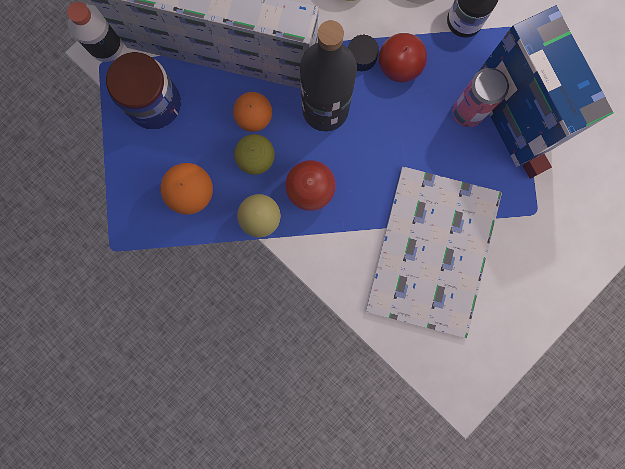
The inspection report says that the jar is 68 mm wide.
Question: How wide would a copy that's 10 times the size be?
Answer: 680 mm

